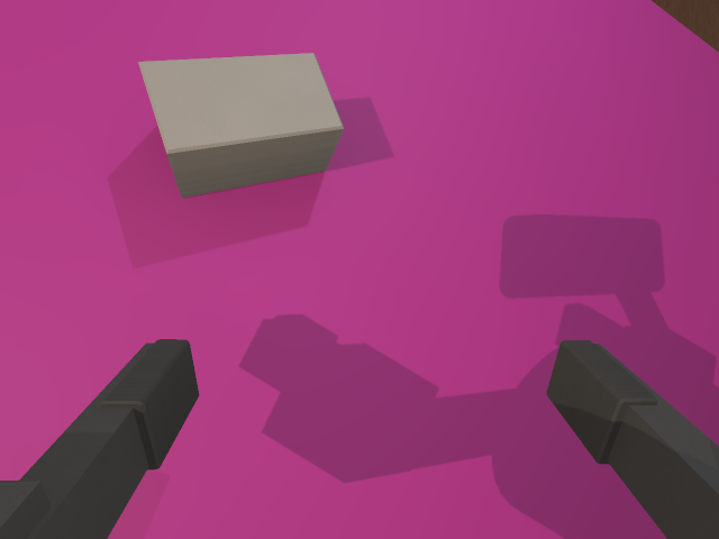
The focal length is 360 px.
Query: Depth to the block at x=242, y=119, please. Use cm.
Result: Close to 12.1cm.
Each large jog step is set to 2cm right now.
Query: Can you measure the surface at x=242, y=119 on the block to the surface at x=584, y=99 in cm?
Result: It's about 23.5cm.
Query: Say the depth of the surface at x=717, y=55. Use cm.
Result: Approximately 31.9cm.
